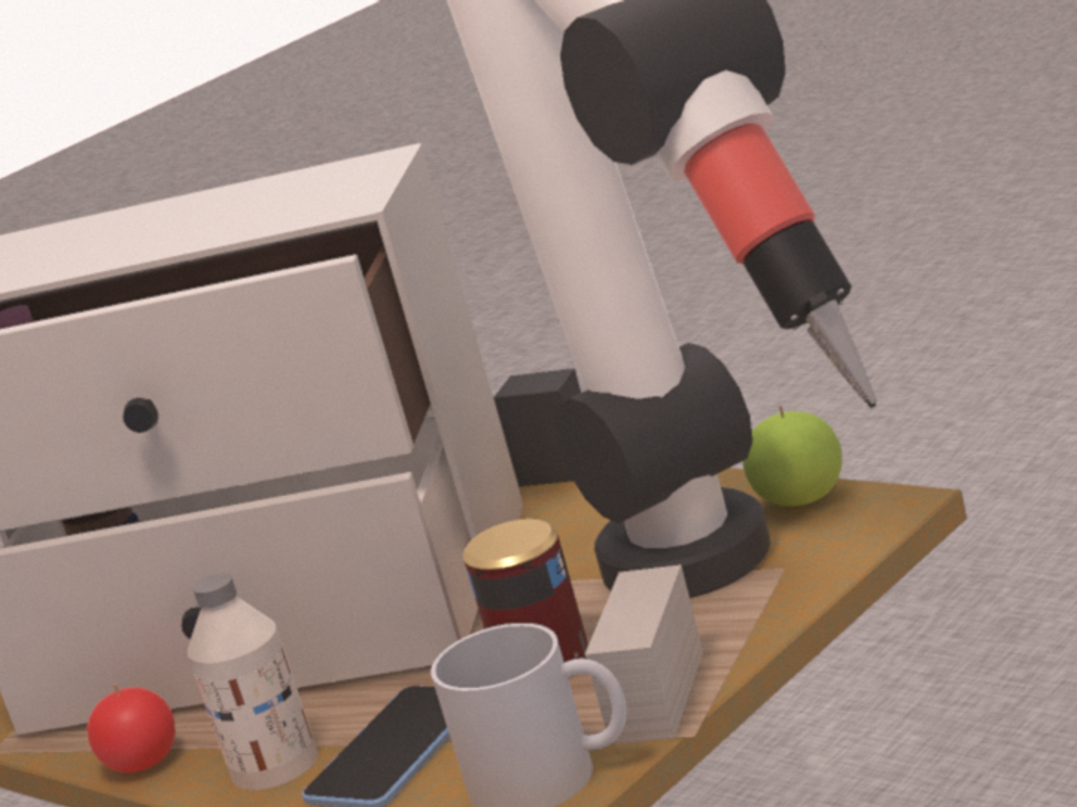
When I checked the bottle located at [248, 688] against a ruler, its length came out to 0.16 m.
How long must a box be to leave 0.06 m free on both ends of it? 0.28 m
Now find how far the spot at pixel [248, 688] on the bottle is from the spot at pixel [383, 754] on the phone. roughly 0.11 m
